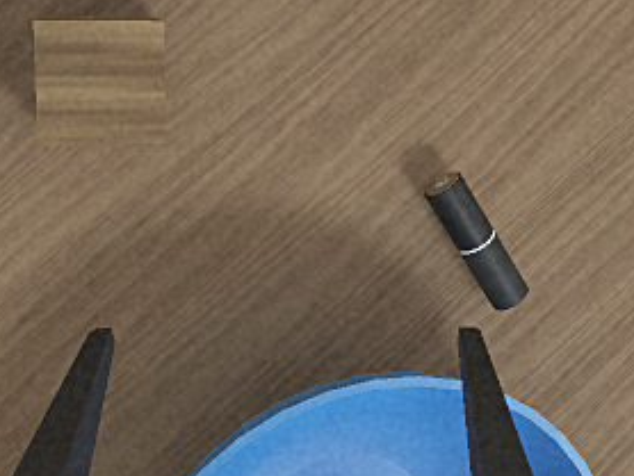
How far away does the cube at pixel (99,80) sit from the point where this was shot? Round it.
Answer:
Roughly 0.24 m
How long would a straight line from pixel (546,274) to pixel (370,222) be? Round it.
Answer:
Roughly 0.07 m
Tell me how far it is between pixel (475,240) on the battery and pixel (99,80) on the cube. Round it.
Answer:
Roughly 0.13 m
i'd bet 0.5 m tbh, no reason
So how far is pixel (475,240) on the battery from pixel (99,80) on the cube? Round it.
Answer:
Roughly 0.13 m
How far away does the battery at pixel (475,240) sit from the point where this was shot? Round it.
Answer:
Roughly 0.3 m
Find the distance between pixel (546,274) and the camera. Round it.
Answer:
Roughly 0.33 m
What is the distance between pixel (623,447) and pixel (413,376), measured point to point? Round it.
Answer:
Roughly 0.13 m
